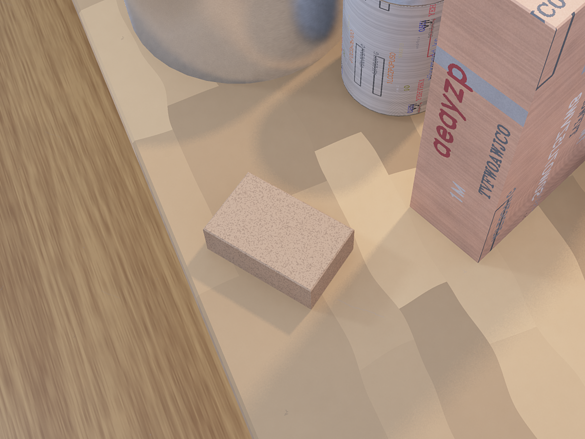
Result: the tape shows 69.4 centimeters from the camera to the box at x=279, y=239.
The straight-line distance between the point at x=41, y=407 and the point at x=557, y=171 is 134.8 centimeters.
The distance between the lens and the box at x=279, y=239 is 69.4 centimeters.
